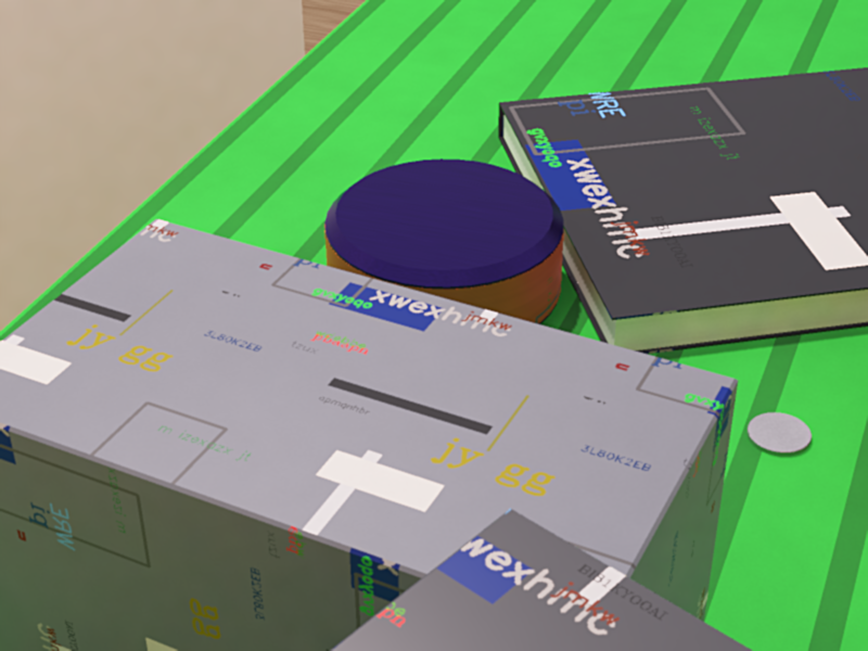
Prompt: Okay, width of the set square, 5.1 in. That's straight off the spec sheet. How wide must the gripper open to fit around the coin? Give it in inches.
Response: roughly 0.8 in

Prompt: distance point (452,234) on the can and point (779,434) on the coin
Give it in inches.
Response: roughly 5.1 in

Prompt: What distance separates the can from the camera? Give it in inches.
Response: roughly 20 in

